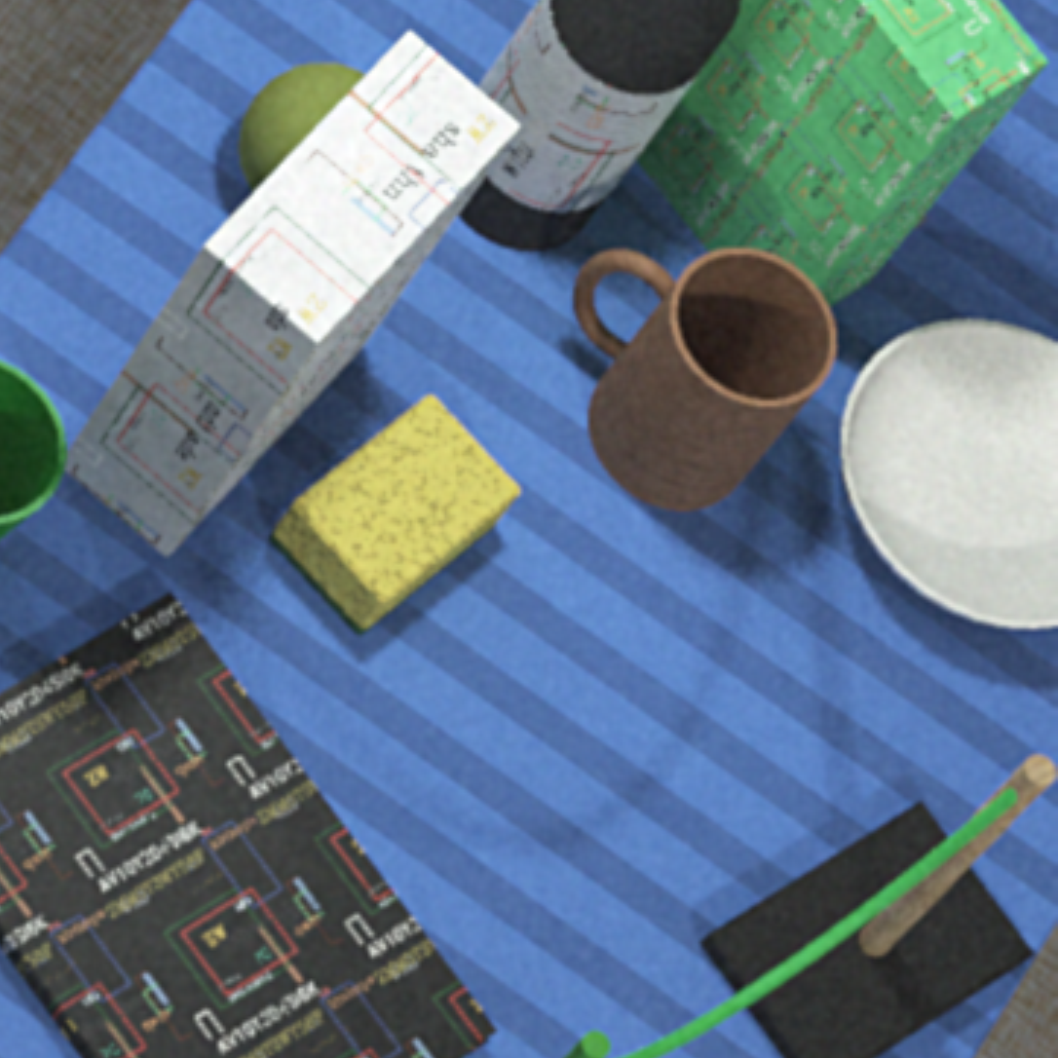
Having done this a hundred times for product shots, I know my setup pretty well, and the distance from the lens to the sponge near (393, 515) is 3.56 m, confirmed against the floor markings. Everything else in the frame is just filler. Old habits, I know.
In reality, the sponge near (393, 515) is 0.06 m wide.
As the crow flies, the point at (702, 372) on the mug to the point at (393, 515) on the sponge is 0.15 m.
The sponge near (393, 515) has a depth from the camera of 3.56 m.
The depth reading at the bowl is 3.7 m.
